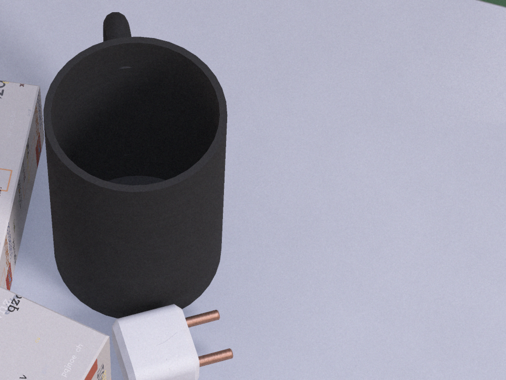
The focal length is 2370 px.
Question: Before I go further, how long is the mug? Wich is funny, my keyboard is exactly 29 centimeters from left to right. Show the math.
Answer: Distance ≈ 99.0 cm
Opposite edges: (127, 21), (150, 309)
Size in the image = √((150 - 127)² + (309 - 21)²) = 289 px
True size = distance × size in the image / focal length = 99.0 × 289 / 2370 = 12.1 cm
